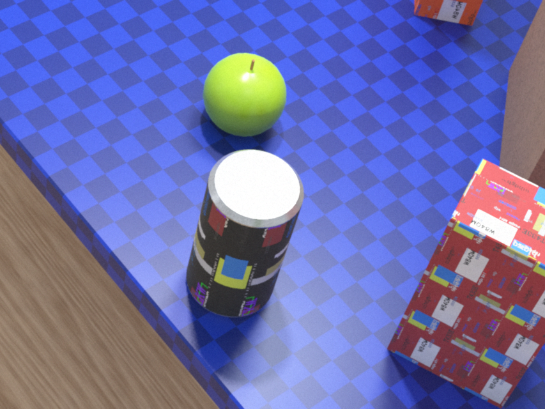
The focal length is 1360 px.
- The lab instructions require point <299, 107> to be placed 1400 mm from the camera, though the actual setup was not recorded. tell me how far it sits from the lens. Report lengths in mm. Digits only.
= 1131
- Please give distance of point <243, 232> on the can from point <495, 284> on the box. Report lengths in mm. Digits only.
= 171
